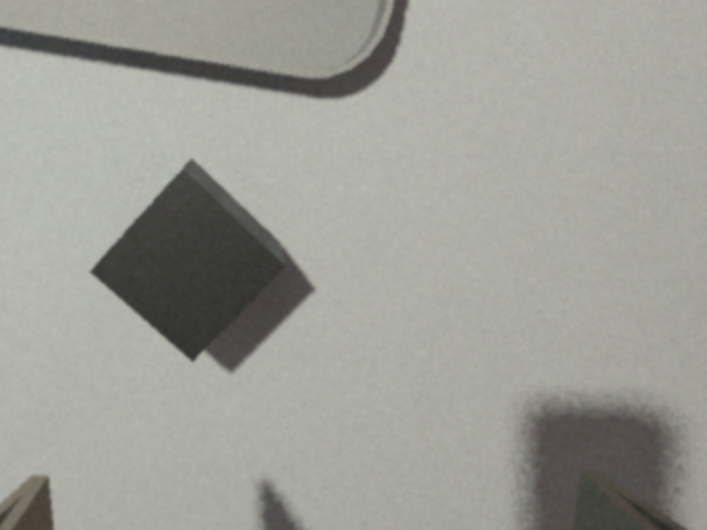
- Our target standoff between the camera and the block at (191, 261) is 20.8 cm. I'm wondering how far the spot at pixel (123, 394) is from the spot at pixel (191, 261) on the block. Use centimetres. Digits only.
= 8.2
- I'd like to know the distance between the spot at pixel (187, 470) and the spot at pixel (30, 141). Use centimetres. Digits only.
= 14
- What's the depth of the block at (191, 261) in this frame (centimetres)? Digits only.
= 25.4
